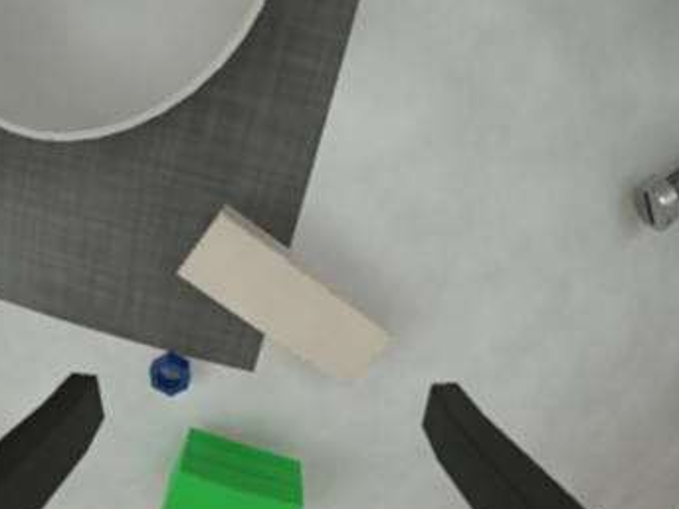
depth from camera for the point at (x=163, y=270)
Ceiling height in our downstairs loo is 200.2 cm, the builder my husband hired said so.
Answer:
~20.2 cm
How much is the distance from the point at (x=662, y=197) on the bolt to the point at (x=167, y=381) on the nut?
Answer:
~28 cm
